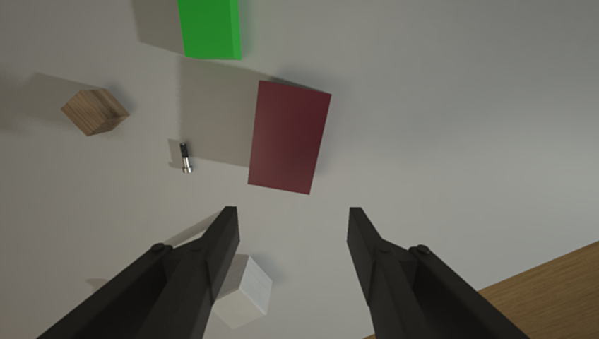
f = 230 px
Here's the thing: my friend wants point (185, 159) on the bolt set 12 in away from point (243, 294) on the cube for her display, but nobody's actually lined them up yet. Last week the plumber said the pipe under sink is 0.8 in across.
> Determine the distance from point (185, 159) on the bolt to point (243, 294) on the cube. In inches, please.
roughly 5.5 in
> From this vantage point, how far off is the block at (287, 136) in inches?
Somewhere near 6.8 in.
